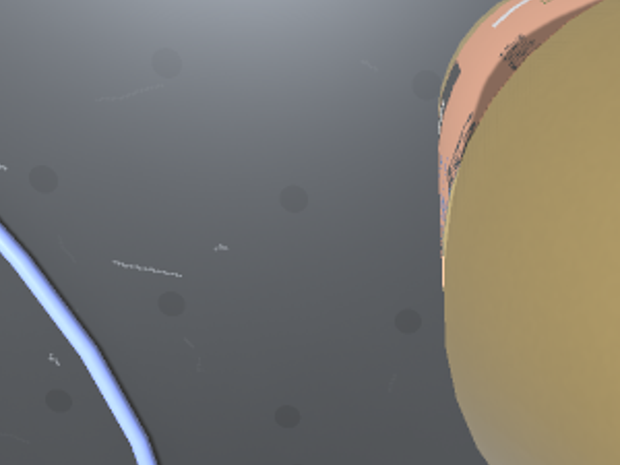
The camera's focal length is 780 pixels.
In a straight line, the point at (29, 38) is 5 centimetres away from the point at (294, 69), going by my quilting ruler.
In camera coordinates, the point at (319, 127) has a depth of 15 centimetres.
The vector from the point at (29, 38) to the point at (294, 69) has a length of 5 centimetres.
